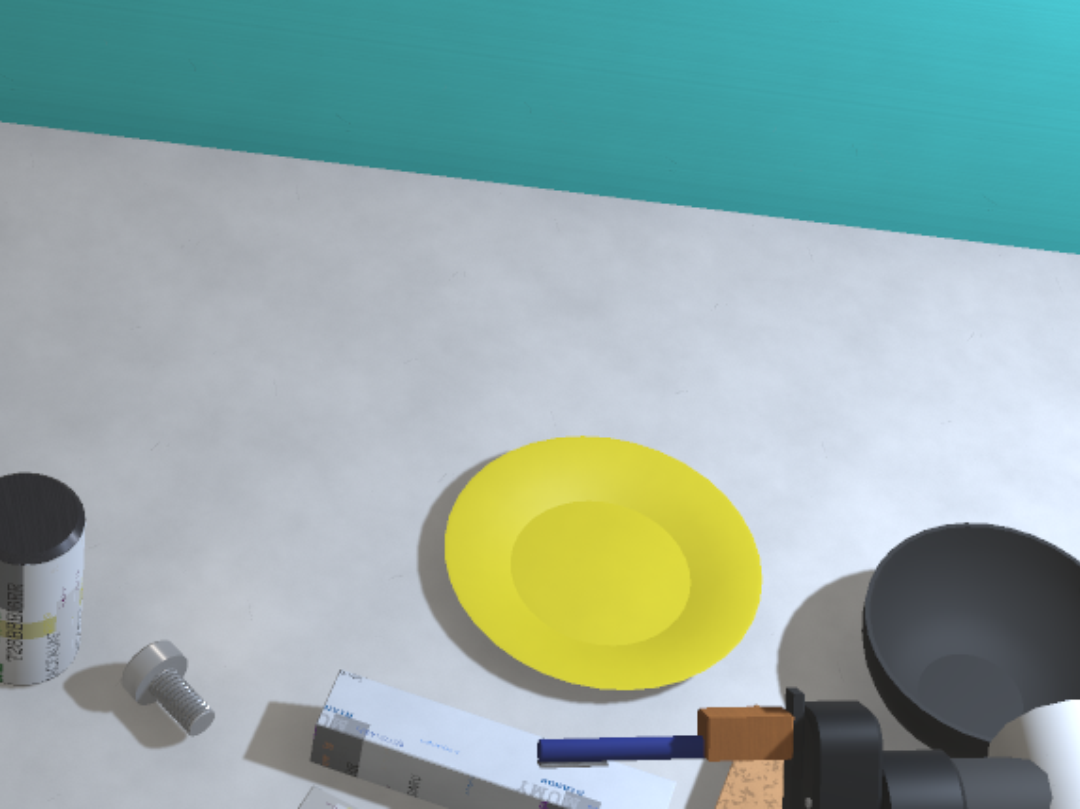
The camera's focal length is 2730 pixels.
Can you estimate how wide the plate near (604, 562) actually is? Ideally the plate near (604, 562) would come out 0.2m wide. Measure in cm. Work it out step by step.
Depth ≈ 170.3 cm
Edges: (450, 512), (754, 613)
Apparent size = √((754 - 450)² + (613 - 512)²) = 320 px
Real size = depth · apparent size / focal length = 170.3 · 320 / 2730 = 20.0 cm
